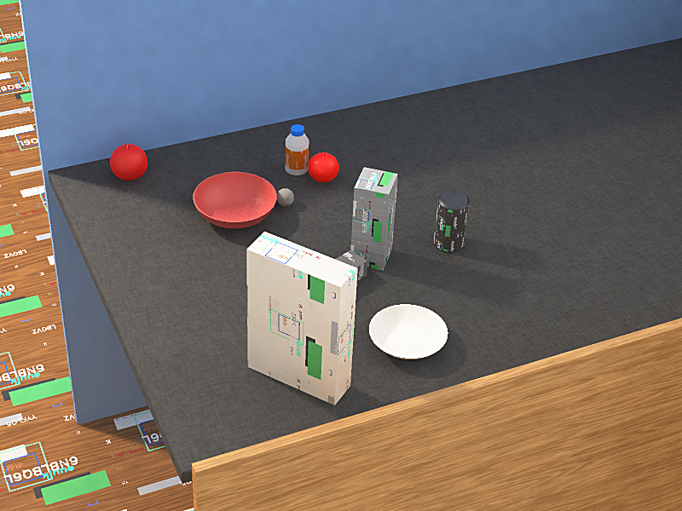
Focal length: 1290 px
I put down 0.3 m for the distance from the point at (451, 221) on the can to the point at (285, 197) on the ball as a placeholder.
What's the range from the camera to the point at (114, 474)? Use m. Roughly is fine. 3.3 m
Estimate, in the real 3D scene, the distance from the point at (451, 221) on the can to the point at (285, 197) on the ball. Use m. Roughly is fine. 0.4 m
